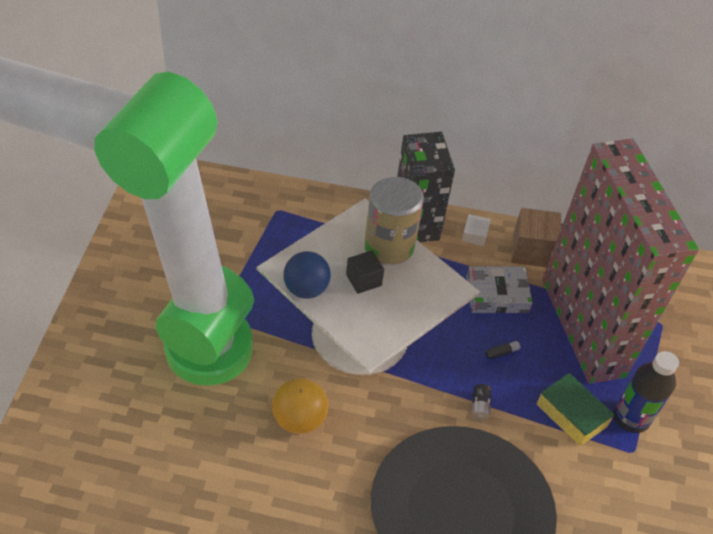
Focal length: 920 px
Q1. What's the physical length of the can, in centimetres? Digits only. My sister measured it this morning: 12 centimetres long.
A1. 12

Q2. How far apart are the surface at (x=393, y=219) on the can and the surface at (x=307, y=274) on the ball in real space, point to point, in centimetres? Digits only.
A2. 14

